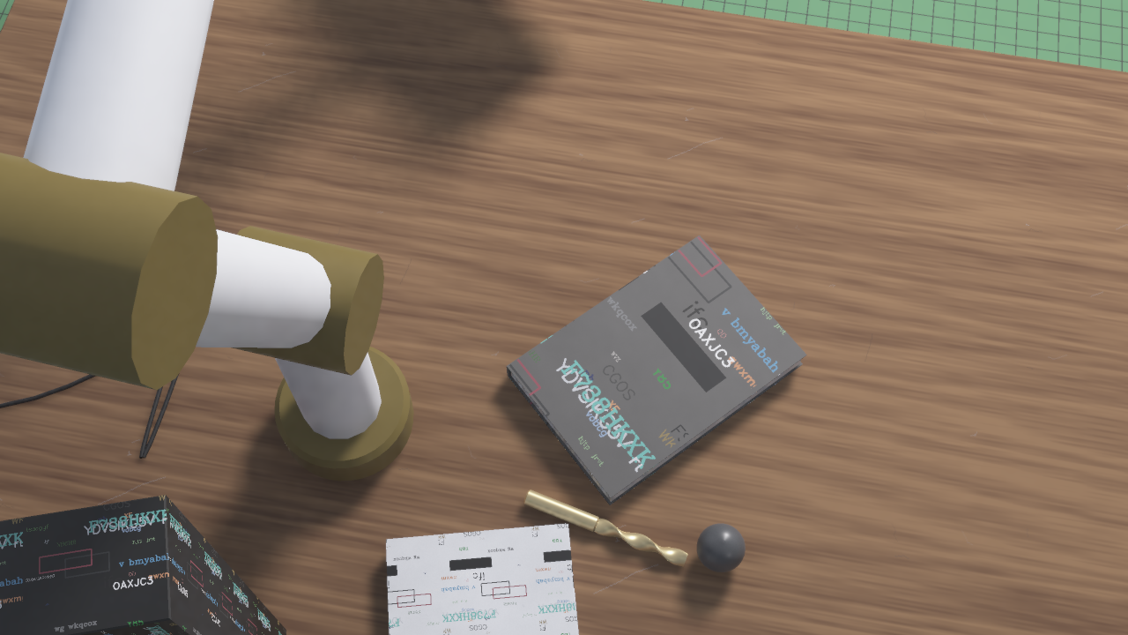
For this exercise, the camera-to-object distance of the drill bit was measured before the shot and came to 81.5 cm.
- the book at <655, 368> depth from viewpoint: 85 cm
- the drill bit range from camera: 81.5 cm
